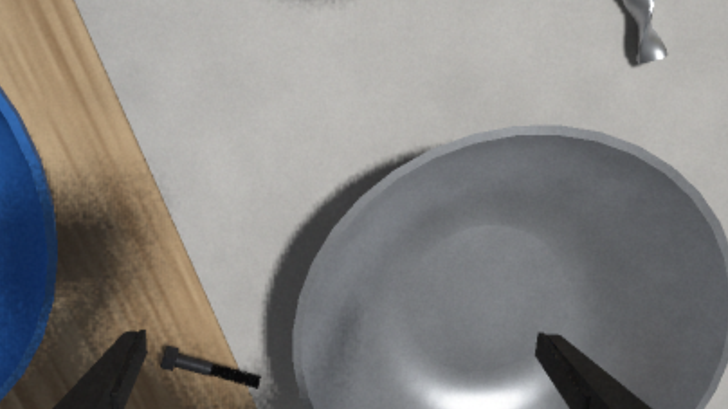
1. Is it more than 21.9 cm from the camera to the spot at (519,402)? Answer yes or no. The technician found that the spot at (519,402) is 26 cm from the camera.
yes
